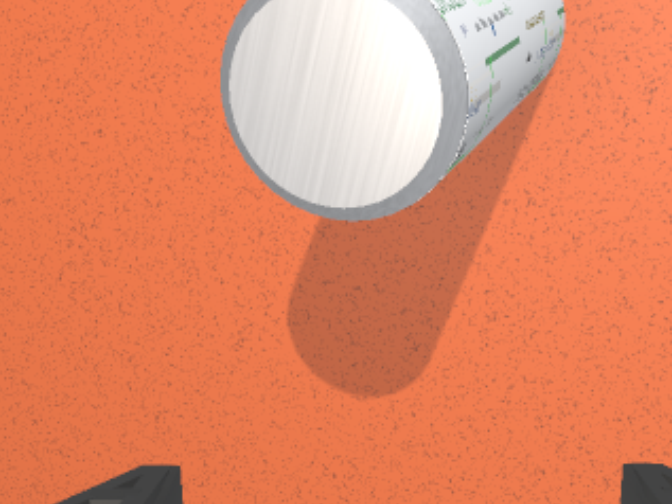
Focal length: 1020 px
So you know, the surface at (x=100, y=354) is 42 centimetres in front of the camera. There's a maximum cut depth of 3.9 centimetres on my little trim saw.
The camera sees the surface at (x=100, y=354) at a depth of 42 centimetres.
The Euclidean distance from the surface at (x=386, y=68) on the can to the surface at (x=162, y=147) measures 19.5 centimetres.
